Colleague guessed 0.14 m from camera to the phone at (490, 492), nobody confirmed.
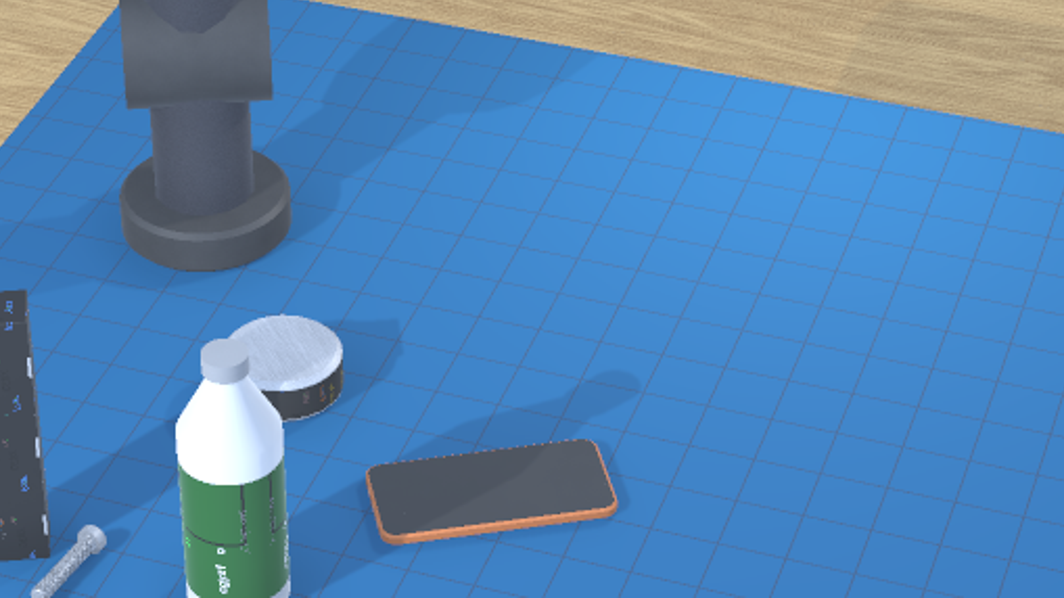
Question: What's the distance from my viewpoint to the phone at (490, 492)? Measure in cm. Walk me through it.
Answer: Physical size ≈ 16.0 cm
Edges: (373, 506), (607, 475)
Size in pixels = √((607 - 373)² + (506 - 475)²) = 236 px
Focal length ≈ 3300 px
Distance from the camera = focal length × physical size / size in pixels = 3300 × 16.0 / 236 = 223.7 cm
